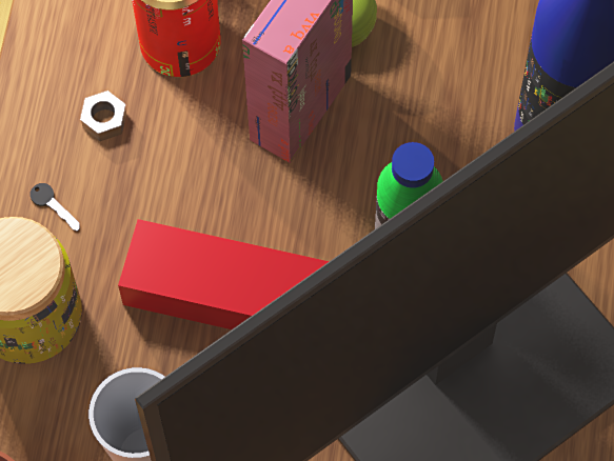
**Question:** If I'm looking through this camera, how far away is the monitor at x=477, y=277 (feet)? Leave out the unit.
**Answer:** 4.5

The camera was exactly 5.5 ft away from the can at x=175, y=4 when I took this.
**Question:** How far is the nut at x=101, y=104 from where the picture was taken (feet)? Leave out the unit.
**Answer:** 5.8

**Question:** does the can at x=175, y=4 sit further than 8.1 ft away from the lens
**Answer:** No

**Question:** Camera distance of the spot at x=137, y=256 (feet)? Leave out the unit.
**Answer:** 5.5

